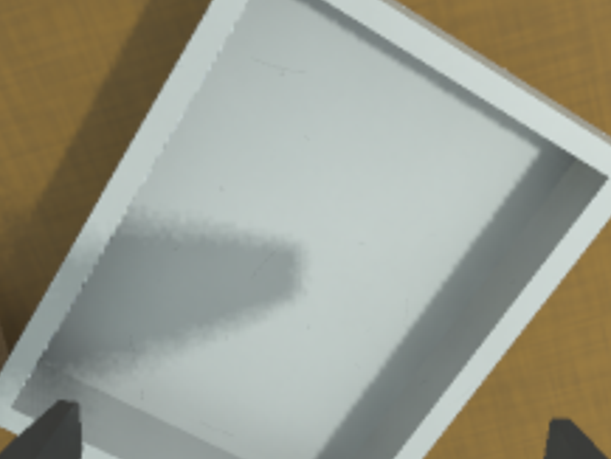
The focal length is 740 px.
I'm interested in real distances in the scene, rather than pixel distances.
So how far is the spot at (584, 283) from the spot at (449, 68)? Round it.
Around 3 inches, point to point.

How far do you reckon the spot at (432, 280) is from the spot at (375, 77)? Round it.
It comes to 2 inches.

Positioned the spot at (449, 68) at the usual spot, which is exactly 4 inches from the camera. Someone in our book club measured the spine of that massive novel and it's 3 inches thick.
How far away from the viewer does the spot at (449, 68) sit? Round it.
That's 4 inches.

